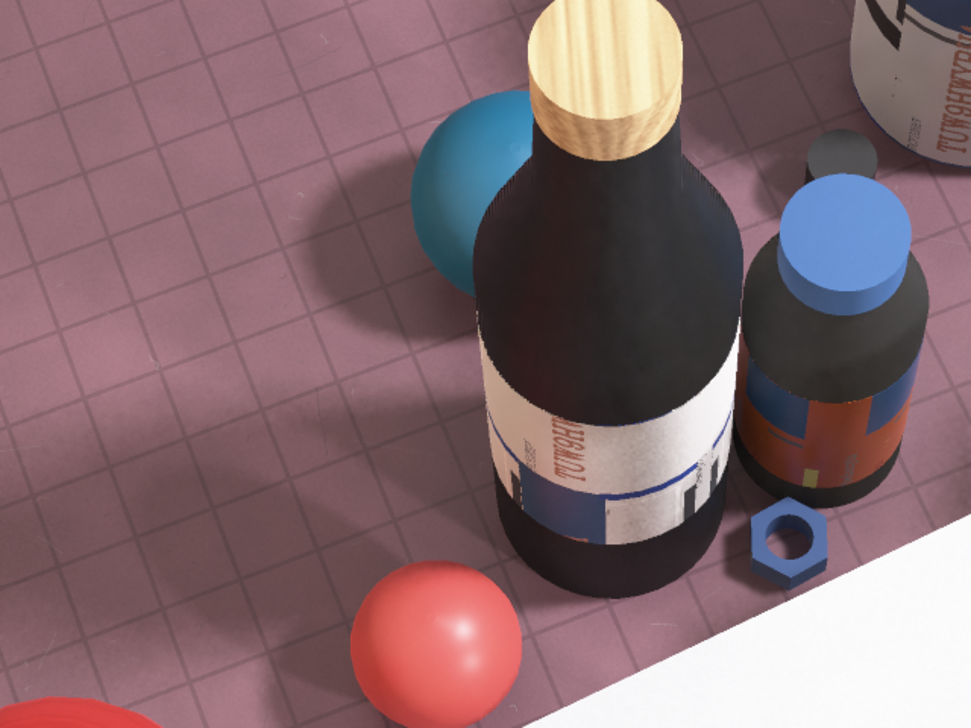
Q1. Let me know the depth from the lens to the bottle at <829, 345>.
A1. Looks like 72.3 centimeters.

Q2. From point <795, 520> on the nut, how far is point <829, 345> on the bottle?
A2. My estimate is 8.7 centimeters.

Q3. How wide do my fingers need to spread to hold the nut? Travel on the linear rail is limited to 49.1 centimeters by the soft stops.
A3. Probably around 1.9 centimeters.

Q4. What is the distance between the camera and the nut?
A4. It's roughly 79.8 centimeters from the lens.

